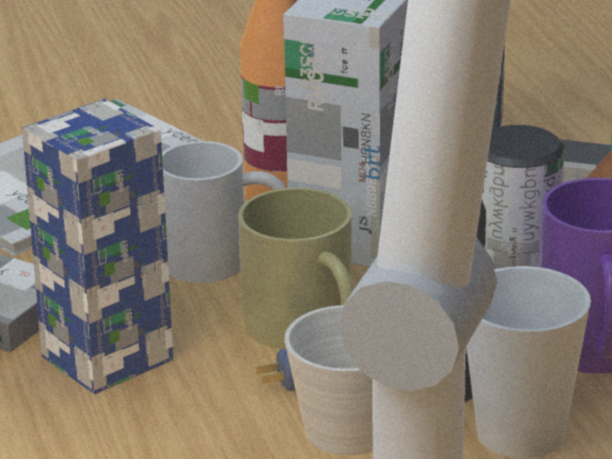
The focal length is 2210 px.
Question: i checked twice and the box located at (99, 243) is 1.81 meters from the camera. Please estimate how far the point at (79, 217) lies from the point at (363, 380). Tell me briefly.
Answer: Straight line: 0.27 meters.

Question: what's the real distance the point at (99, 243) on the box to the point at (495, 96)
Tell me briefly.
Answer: Straight line: 0.46 meters.

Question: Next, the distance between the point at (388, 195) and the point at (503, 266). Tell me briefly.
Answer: Straight line: 0.47 meters.

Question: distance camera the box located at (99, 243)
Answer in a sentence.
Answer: That's 1.81 meters.

